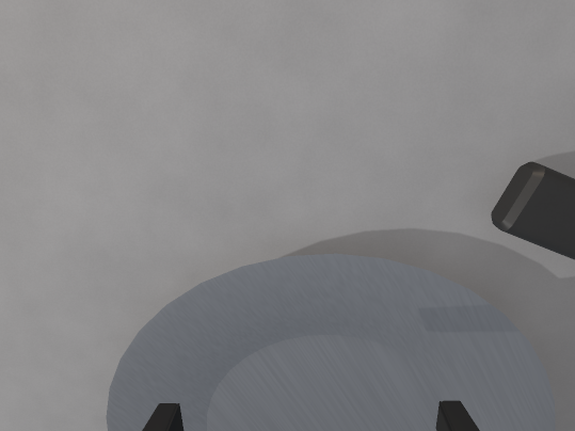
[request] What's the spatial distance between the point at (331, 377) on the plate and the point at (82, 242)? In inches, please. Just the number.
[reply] 5.7
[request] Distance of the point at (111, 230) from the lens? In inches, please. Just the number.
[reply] 7.3
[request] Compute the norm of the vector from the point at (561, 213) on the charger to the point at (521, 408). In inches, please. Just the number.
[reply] 4.3
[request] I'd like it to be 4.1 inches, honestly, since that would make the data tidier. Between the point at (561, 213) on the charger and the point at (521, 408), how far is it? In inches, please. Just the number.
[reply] 4.3
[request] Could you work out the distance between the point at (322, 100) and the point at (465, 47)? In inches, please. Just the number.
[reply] 2.3
